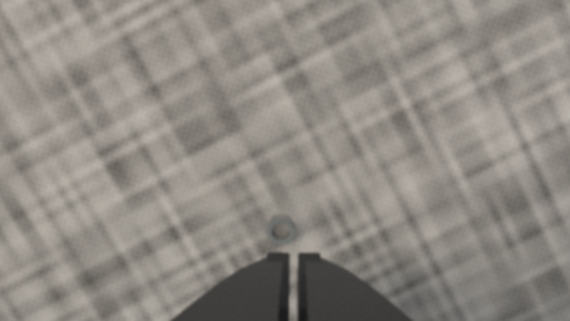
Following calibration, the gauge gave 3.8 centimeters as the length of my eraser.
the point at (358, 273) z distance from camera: 22.5 centimeters.
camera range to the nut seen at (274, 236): 21.9 centimeters.
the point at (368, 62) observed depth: 20.8 centimeters.
